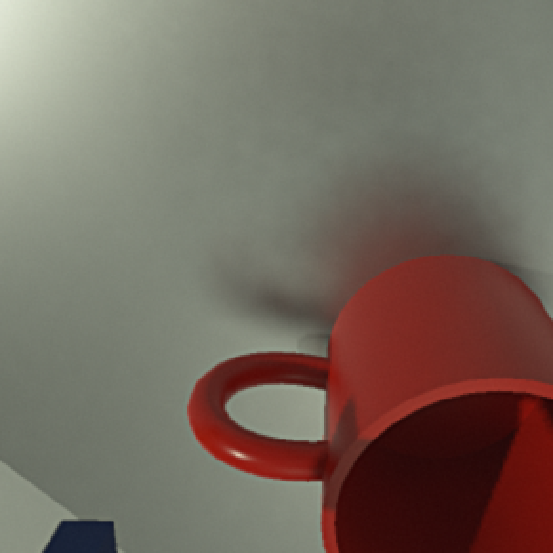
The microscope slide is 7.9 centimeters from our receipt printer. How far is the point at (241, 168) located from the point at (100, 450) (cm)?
11.2
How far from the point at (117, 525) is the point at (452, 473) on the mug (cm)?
12.3
